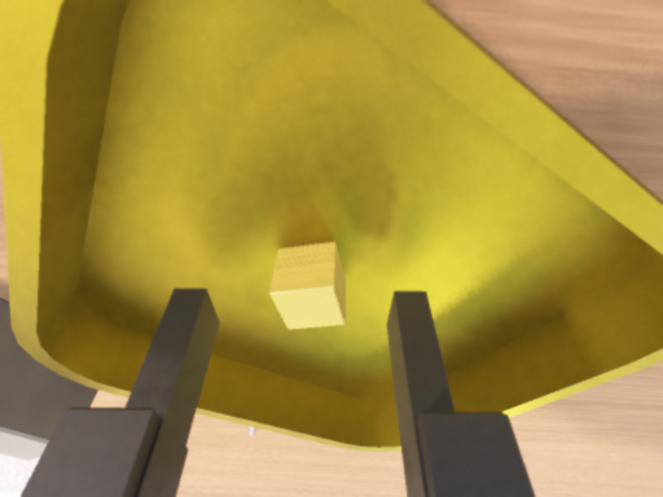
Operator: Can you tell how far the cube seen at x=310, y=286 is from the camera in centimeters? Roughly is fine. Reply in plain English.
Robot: 11 cm from the camera.
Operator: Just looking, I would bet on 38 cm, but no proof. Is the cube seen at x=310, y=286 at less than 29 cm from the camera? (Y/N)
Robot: Y
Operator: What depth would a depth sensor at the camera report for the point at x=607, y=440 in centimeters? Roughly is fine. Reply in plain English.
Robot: It's 27 cm away.
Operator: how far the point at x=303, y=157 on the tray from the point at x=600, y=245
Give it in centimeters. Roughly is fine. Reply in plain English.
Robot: Straight line: 11 cm.
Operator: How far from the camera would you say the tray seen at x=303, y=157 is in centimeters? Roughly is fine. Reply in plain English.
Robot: I'd say 10 cm.
